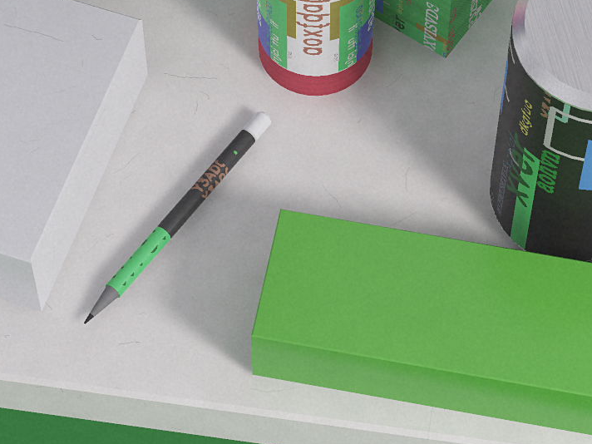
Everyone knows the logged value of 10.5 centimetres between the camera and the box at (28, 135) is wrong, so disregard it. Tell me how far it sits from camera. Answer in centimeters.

90.4

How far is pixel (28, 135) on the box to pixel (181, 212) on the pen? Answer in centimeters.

6.7

